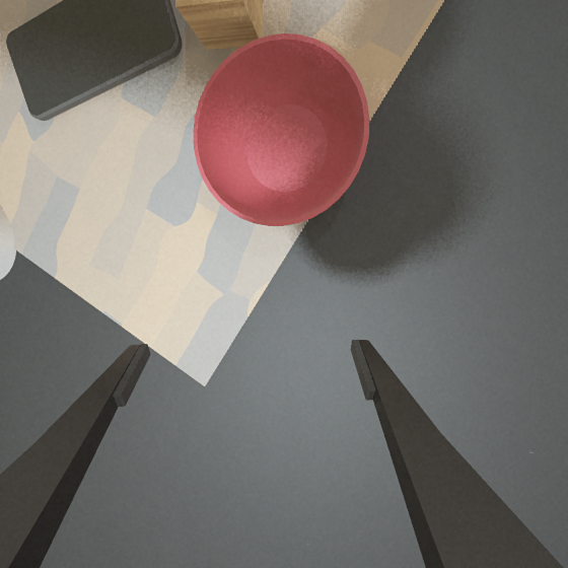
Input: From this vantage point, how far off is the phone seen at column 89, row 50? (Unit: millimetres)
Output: It's roughly 236 mm from the lens.
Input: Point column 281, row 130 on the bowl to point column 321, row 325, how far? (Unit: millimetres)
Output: Estimated: 150 mm.
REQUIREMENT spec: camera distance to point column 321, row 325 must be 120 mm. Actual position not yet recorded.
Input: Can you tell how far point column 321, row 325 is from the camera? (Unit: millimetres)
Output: Depth: 240 mm.
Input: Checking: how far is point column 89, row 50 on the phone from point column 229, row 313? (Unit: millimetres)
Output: It comes to 236 mm.
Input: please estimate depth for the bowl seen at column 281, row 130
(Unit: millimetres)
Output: Maybe 219 mm.
